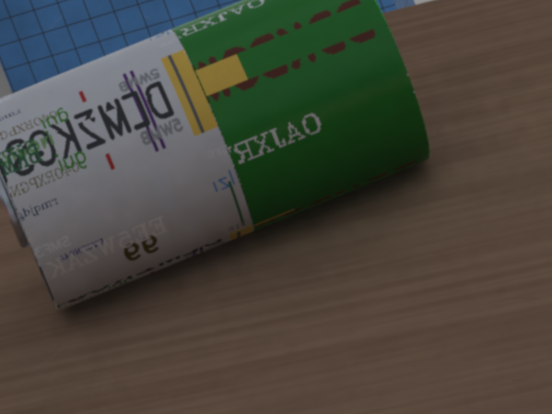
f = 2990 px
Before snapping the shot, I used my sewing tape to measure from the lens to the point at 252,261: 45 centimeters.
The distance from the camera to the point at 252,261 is 45 centimeters.
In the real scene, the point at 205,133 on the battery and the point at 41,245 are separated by 3 centimeters, point to point.
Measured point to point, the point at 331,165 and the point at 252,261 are 2 centimeters apart.
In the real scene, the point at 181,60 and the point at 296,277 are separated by 4 centimeters, point to point.
